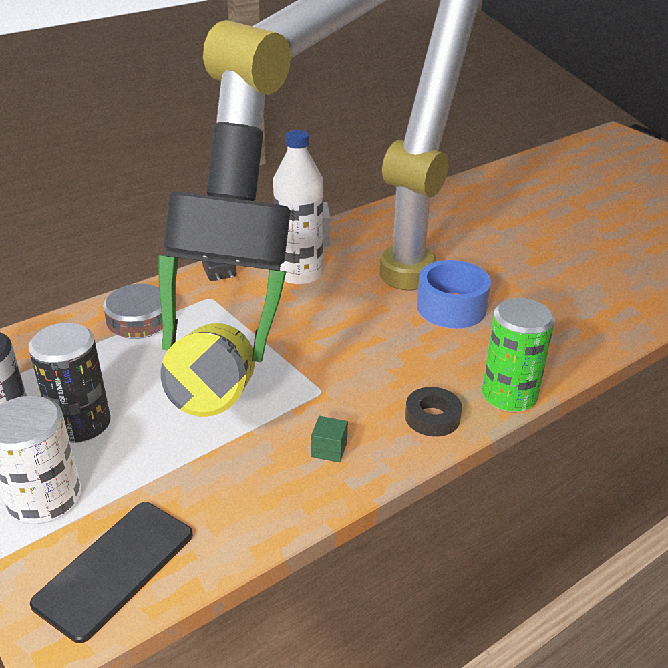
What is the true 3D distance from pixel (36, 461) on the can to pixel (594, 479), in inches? That's roughly 62.9 inches.
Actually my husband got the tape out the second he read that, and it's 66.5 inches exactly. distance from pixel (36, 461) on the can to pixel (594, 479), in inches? I get 66.5 inches.
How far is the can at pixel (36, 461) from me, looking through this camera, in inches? It's 31.3 inches away.
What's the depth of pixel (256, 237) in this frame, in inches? That's 34.4 inches.
